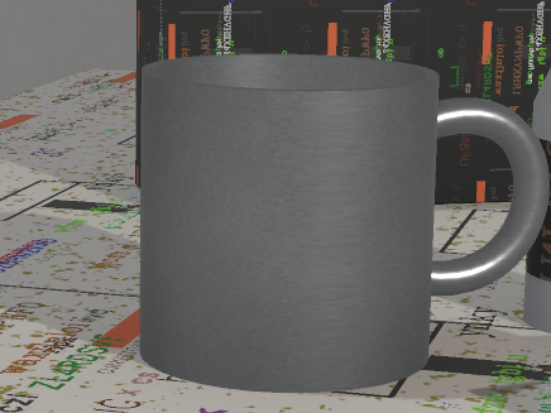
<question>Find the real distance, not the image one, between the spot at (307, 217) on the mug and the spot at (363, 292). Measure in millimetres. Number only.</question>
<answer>25</answer>
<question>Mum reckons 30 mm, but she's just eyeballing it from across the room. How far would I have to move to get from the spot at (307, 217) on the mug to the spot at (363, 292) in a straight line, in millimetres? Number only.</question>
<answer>25</answer>
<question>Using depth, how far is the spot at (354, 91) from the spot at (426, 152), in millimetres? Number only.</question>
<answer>33</answer>
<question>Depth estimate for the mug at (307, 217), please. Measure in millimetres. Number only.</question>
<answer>490</answer>
